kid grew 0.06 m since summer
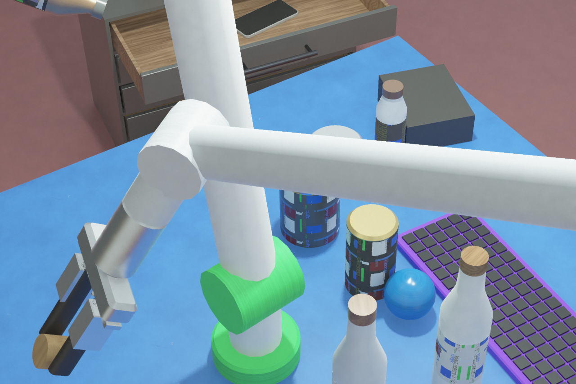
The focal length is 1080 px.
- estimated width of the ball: 0.06 m
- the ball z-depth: 1.36 m
